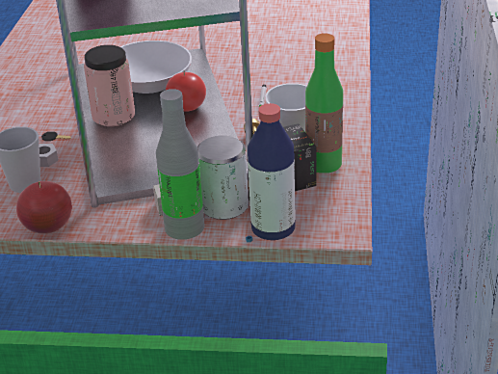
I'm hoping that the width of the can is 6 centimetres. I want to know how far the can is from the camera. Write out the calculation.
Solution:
Physical size ≈ 6.9 cm
Opposite edges: (200, 179), (246, 175)
Size in the image = sqrt((246 - 200)^2 + (179 - 175)^2) = 46 px
Focal length ≈ 910 px
Depth = focal length * physical size / size in the image = 910 * 6.9 / 46 = 136.5 cm
